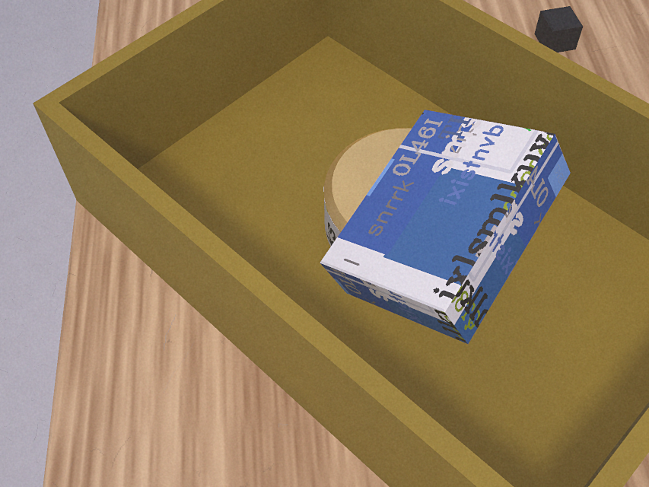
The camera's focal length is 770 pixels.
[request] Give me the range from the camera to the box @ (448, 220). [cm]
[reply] around 31.6 cm
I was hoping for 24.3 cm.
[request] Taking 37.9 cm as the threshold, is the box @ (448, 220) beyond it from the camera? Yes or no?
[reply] no
